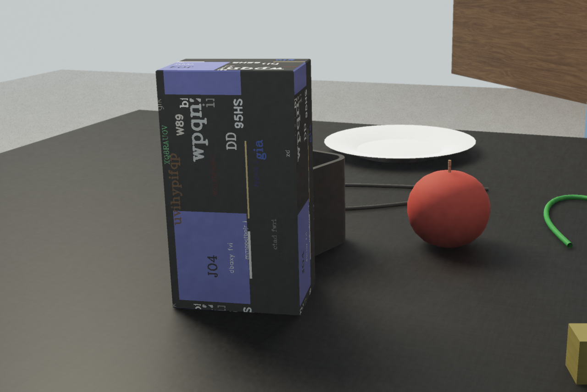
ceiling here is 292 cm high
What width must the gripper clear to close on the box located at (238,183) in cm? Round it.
10
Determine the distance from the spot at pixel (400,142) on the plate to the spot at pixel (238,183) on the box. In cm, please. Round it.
53
